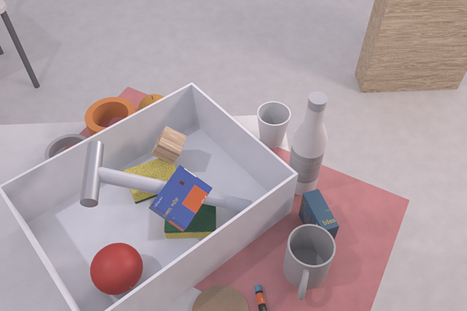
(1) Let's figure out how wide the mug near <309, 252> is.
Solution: 2.7 inches
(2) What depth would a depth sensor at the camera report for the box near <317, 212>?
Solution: 29.6 inches
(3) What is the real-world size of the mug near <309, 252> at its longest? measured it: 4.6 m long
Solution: That 4.6 m doesn't fit this picture. I'd estimate 4.6 inches.
